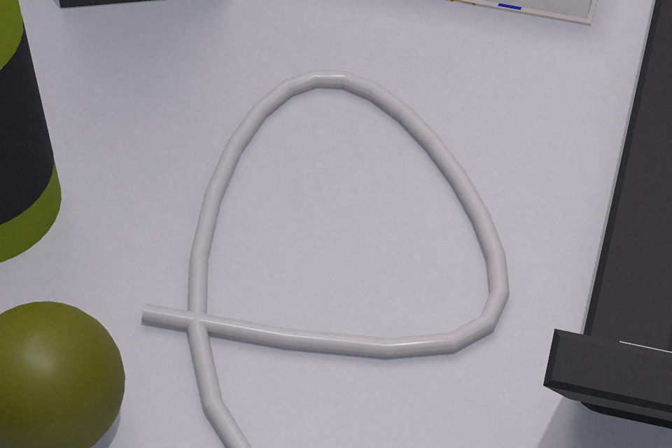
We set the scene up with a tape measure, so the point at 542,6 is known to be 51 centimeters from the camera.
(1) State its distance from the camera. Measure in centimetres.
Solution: The camera depth at the point at 542,6 is 51 centimeters.
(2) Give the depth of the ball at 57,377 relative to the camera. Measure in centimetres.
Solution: The distance between the lens and the ball at 57,377 is 37.9 centimeters.
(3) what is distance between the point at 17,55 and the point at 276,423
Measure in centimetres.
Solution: The Euclidean distance from the point at 17,55 to the point at 276,423 measures 11.7 centimeters.
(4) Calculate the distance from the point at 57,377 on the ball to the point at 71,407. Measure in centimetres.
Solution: The 3D distance between the point at 57,377 on the ball and the point at 71,407 comes to 0.8 centimeters.
